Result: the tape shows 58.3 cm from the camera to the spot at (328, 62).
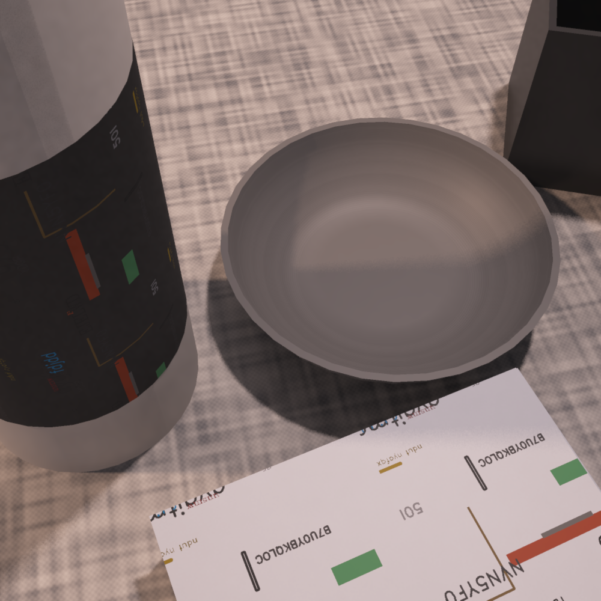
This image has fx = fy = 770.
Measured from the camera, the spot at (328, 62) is 58.3 cm away.
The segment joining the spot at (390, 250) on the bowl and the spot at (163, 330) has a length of 17.6 cm.
